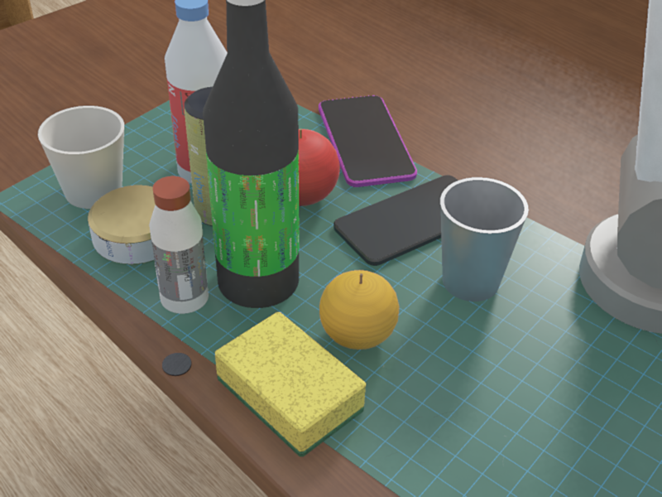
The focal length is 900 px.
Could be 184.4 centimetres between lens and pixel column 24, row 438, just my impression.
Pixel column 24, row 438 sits 163.6 centimetres from the camera.
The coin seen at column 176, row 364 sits 76 centimetres from the camera.
